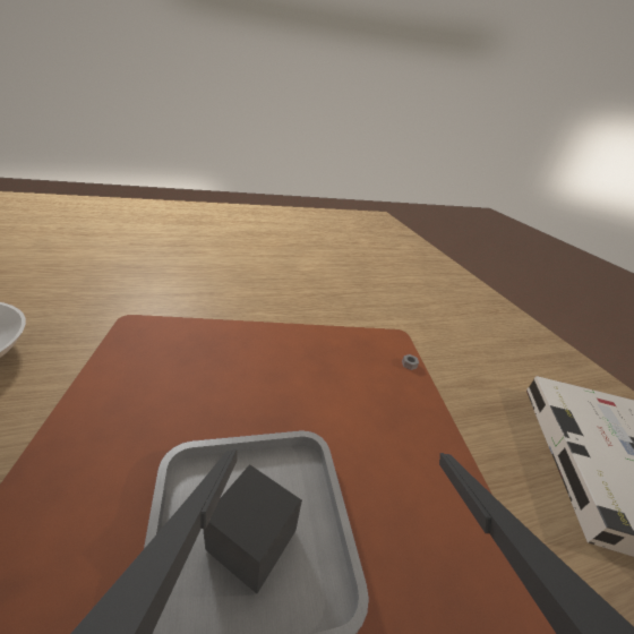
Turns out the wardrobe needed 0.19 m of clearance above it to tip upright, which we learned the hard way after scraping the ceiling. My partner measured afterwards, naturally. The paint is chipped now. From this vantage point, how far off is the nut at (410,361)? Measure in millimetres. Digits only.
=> 395
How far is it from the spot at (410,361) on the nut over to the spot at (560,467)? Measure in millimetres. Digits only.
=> 165
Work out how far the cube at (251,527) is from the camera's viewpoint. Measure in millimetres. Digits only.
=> 186
